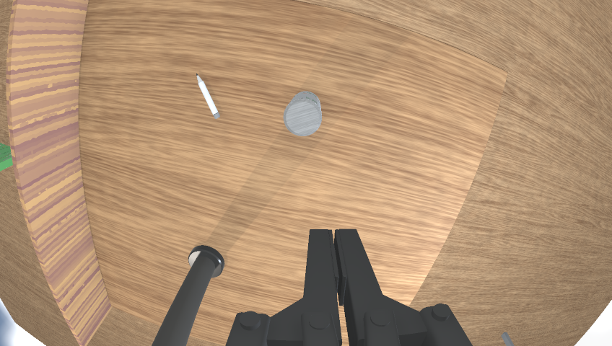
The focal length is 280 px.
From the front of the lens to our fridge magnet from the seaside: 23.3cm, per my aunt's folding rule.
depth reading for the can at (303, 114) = 37.5cm.
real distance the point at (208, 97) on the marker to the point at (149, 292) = 61.7cm.
